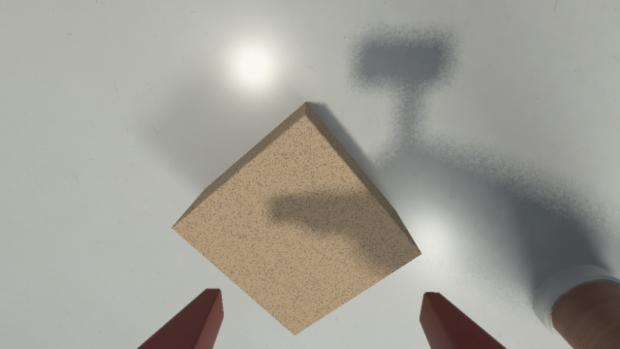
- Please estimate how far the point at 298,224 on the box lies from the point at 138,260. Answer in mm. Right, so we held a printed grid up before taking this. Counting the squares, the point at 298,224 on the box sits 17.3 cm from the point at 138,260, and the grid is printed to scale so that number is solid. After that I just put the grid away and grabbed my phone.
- 173 millimetres
